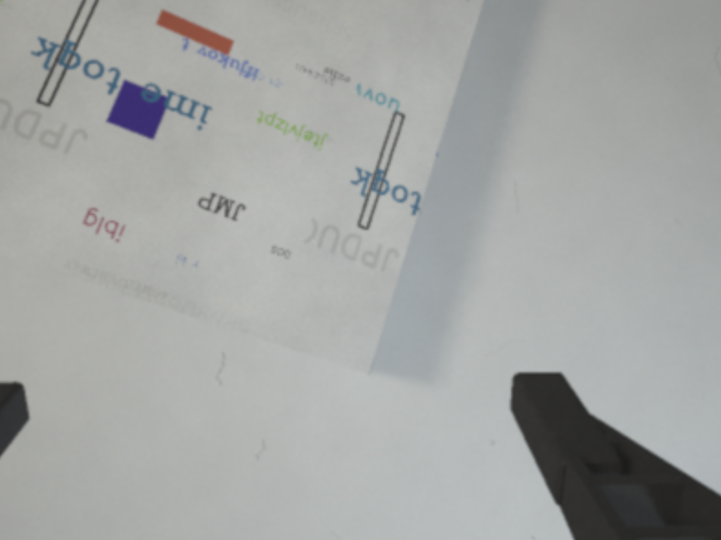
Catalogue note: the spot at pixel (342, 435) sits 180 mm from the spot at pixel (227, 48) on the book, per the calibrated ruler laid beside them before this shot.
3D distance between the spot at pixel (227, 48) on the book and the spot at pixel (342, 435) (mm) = 180
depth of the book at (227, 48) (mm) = 251
